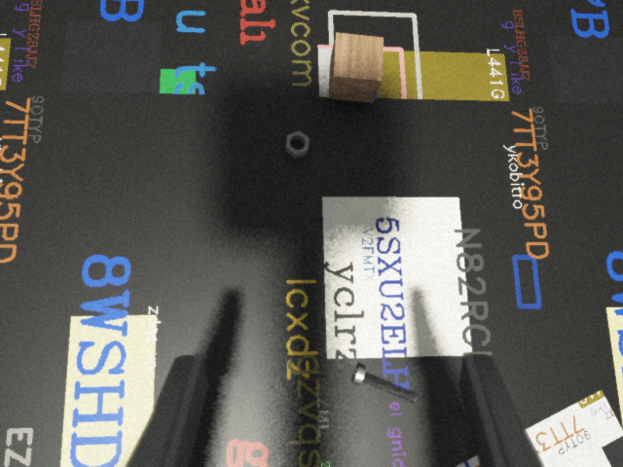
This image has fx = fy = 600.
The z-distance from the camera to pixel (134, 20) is 274 mm.
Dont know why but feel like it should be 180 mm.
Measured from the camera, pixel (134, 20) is 274 mm away.
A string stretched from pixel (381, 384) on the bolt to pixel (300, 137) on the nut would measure 110 mm.
